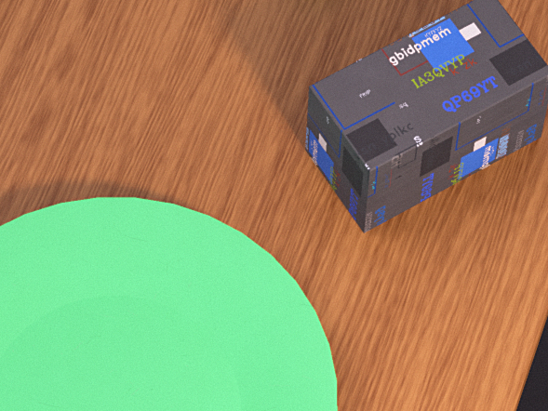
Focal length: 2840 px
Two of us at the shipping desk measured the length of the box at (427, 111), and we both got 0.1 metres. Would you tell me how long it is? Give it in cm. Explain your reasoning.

Real size: about 10.0 cm, as given
So the length is 10.0 cm.
